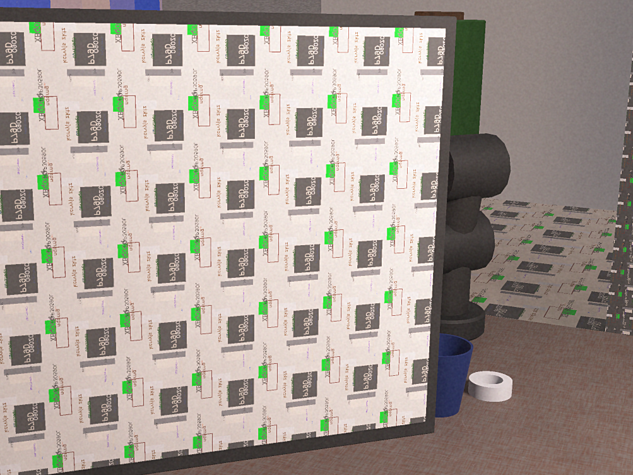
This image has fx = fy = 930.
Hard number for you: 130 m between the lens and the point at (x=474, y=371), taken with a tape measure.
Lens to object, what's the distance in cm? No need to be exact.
That 130 m doesn't fit this picture. I'd estimate 128 cm.

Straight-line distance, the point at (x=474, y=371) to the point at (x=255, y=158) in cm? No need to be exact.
approximately 70 cm

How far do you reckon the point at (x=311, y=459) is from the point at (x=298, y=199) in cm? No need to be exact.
approximately 43 cm

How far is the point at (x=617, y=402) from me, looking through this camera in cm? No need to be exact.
approximately 119 cm

